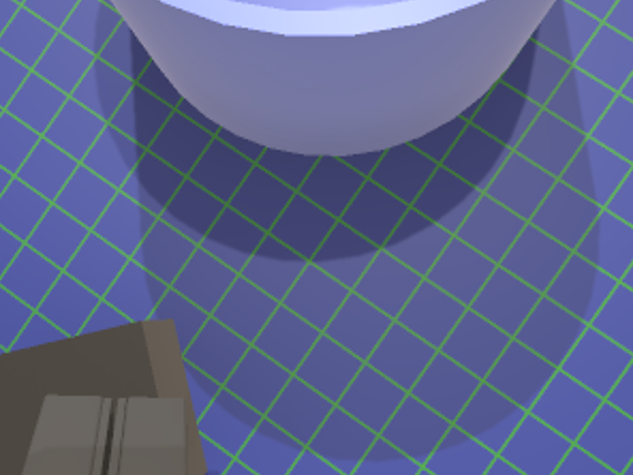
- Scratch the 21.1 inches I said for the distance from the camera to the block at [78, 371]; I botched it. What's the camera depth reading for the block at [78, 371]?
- around 6.3 inches
